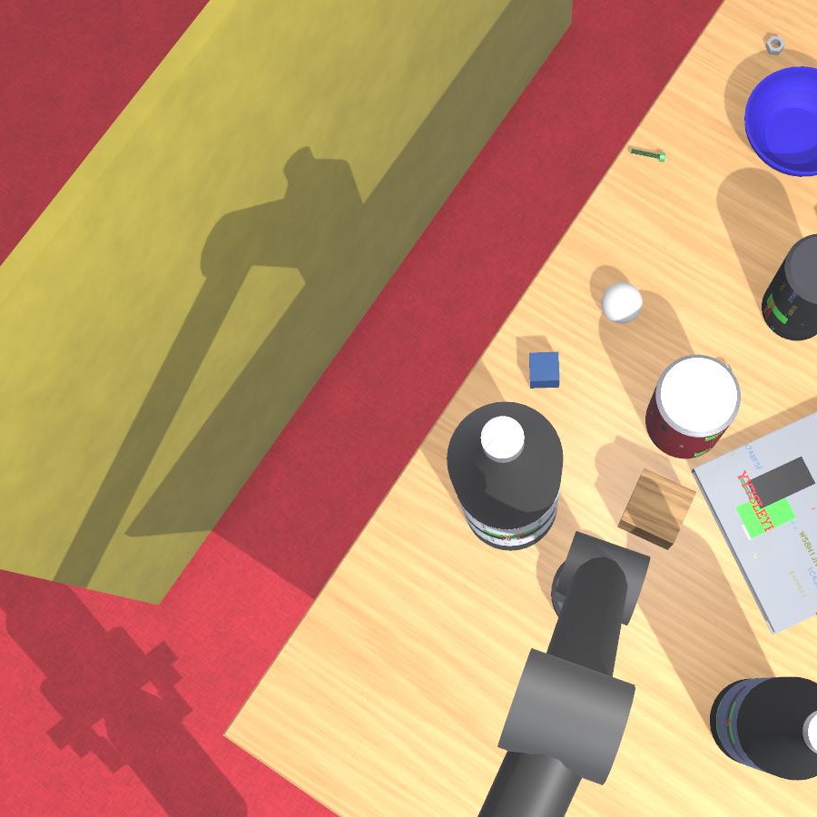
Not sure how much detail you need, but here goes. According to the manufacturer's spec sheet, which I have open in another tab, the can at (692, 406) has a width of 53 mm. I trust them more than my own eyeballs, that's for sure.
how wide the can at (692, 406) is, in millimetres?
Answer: 53 mm
